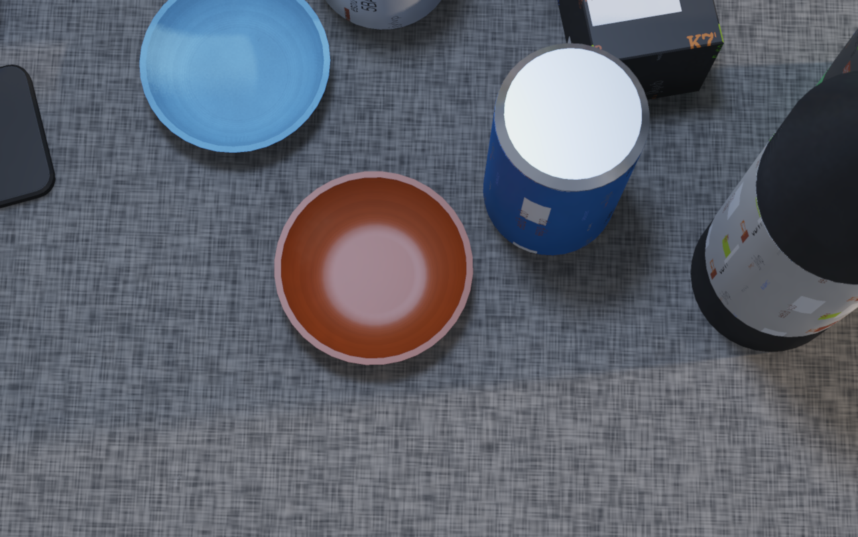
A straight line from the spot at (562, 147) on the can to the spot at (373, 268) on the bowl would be 15 cm long.
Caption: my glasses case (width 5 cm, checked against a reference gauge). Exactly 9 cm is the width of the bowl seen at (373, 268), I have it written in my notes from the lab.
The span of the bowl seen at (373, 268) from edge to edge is 9 cm.
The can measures 6 cm across.
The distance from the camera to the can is 62 cm.
